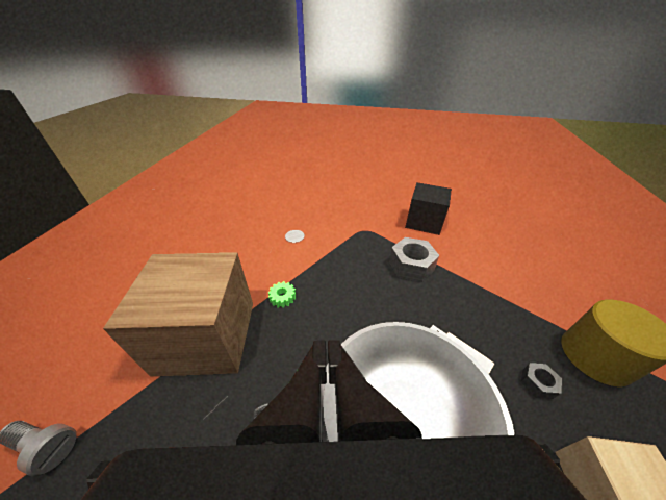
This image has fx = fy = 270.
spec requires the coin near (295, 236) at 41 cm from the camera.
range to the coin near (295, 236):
30.6 cm.
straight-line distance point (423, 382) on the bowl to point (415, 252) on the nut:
12.9 cm.
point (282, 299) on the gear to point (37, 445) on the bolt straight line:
15.5 cm.
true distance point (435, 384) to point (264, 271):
17.5 cm.
